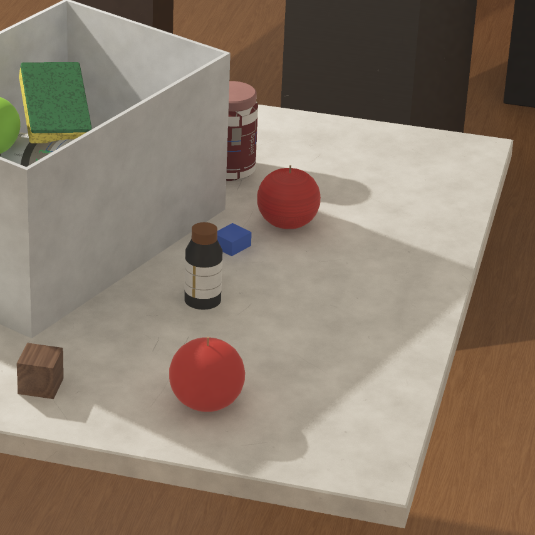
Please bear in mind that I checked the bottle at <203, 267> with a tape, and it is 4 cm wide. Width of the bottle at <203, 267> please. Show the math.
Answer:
True size = 4.0 cm, as given
So the width is 4.0 cm.
